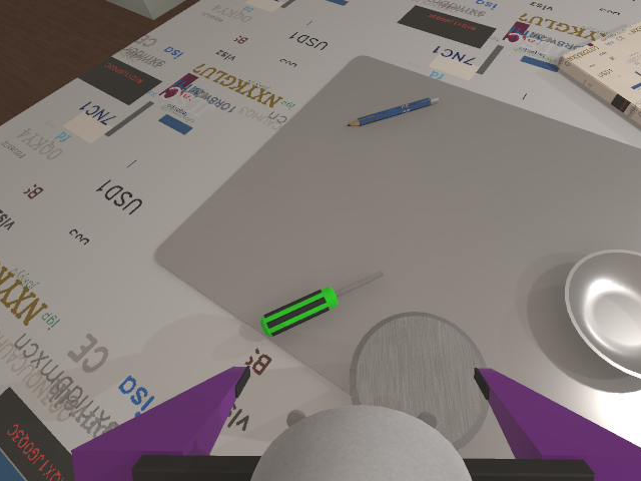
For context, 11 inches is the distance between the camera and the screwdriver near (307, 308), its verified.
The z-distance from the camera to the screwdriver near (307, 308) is 11 inches.
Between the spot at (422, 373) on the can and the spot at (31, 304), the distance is 13.1 inches.
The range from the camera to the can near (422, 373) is 6.6 inches.
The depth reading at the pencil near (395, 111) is 15.5 inches.
